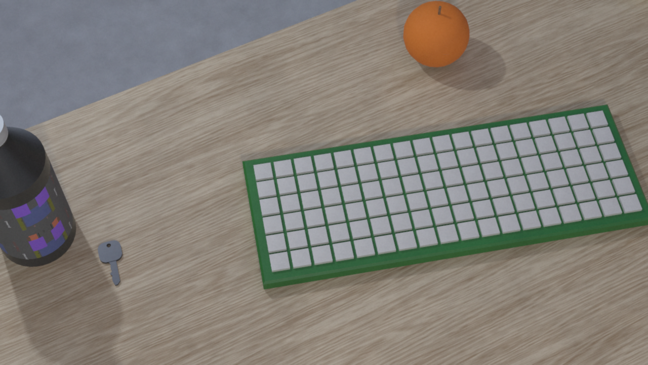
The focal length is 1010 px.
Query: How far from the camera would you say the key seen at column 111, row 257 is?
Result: approx. 0.909 m
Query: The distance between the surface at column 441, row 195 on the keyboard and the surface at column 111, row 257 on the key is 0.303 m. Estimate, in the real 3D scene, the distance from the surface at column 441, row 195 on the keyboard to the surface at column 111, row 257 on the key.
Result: 0.303 m
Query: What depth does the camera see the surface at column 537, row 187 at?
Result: approx. 0.93 m
